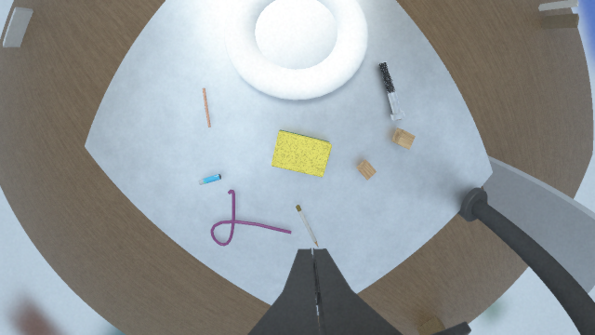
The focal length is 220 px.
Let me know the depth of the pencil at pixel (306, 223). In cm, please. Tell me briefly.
Along the camera's viewing axis, the pencil at pixel (306, 223) is 40.4 cm out.
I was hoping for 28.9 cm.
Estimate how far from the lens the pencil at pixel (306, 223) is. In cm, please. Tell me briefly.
The range from the camera to the pencil at pixel (306, 223) is 40.4 cm.
